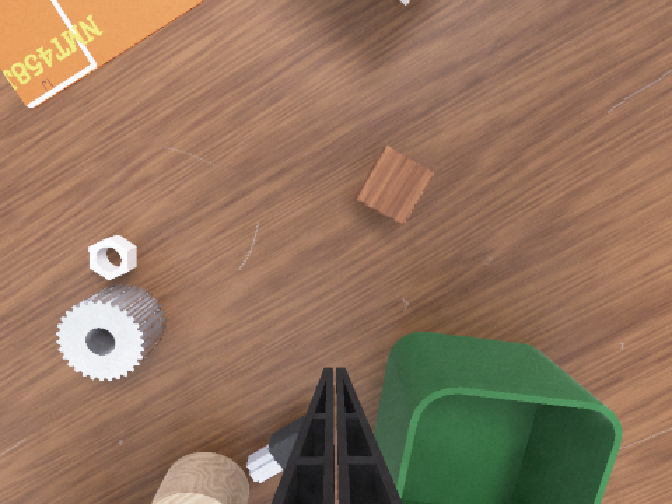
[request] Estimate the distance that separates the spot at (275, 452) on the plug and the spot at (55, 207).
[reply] roughly 14.8 centimetres
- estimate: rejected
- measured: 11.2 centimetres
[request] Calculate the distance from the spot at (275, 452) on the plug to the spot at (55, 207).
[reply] 11.2 centimetres
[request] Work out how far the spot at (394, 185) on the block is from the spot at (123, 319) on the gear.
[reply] roughly 9.1 centimetres
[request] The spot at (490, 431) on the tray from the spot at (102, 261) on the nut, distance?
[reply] roughly 15.1 centimetres
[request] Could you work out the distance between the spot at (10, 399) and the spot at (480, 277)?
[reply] roughly 17.5 centimetres
